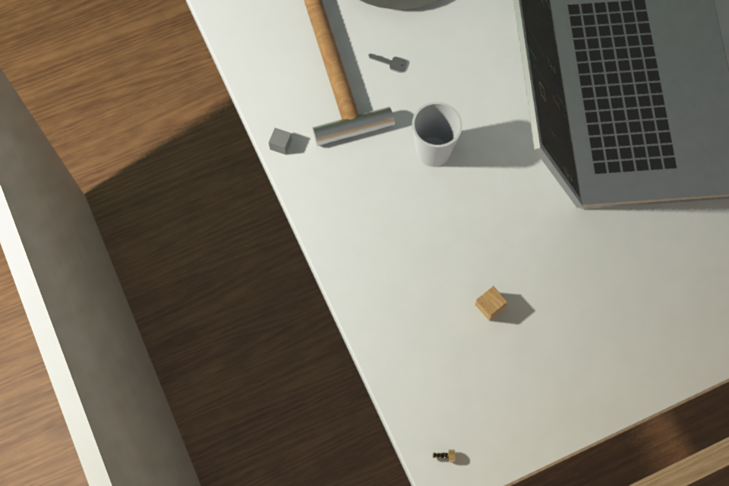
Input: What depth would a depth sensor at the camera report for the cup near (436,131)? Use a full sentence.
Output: The cup near (436,131) has a depth from the camera of 1.44 metres.
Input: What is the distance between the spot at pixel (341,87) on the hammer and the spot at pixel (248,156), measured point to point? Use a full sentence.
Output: The spot at pixel (341,87) on the hammer and the spot at pixel (248,156) are 0.69 metres apart.
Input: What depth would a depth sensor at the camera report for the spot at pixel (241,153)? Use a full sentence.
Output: Measured from the camera, the spot at pixel (241,153) is 2.12 metres away.
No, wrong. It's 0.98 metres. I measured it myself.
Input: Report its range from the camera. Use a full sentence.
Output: Seen from the camera, the spot at pixel (241,153) lies at a depth of 0.98 metres.
